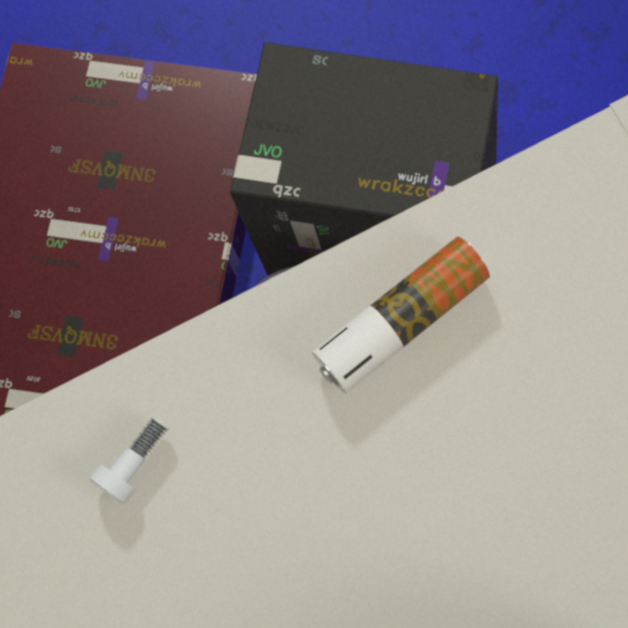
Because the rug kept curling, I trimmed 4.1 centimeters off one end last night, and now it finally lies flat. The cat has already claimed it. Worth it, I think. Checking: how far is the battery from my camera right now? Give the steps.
Actual size ≈ 1.4 cm
Edge pixels: (384, 294), (417, 335)
Size in pixels = sqrt((417 - 384)^2 + (335 - 294)^2) = 53 px
Focal length ≈ 1420 px
Distance from the camera = focal length * actual size / size in pixels = 1420 * 1.4 / 53 = 37.5 cm
